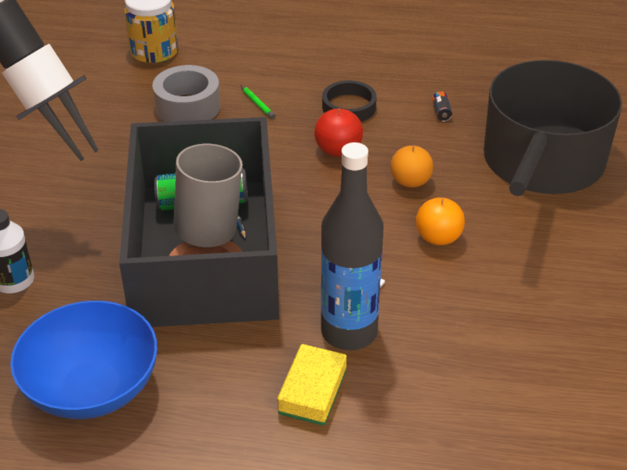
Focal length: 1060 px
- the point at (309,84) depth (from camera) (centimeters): 185
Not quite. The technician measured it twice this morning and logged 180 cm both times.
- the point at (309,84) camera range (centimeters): 180
